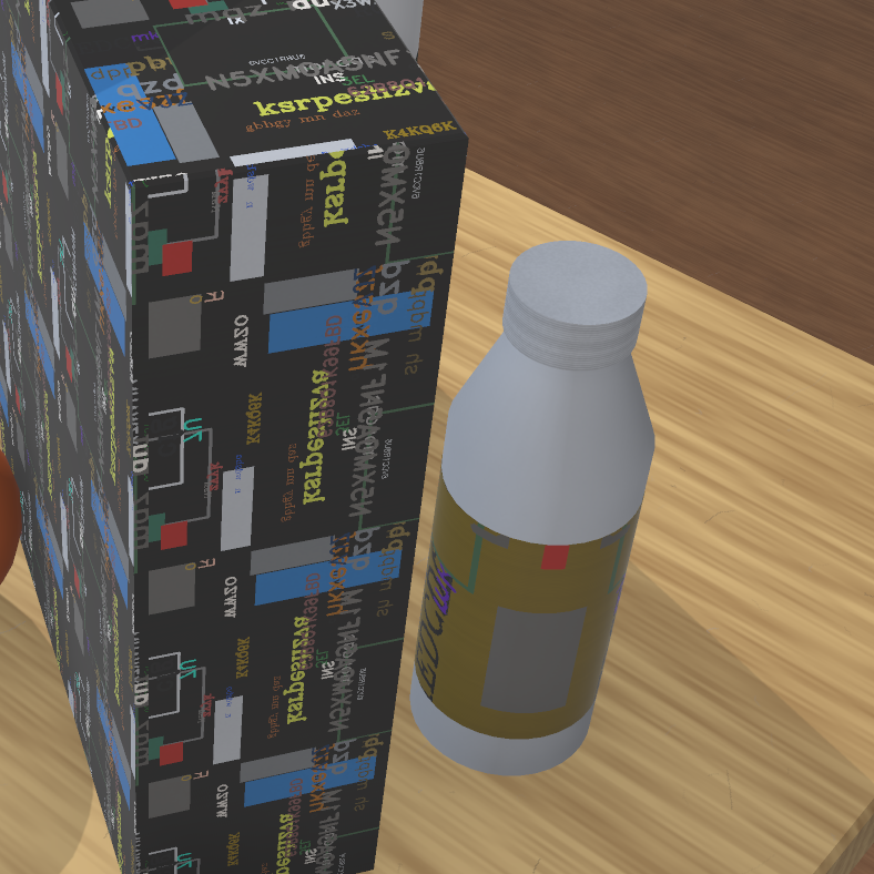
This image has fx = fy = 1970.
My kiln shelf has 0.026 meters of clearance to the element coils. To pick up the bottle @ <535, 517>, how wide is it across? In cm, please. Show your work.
Distance ≈ 46.1 cm
Opposite edges: (438, 485), (635, 529)
Apparent span = √((635 − 438)² + (529 − 485)²) = 202 px
Real span = distance × apparent span / focal length = 46.1 × 202 / 1970 = 4.7 cm
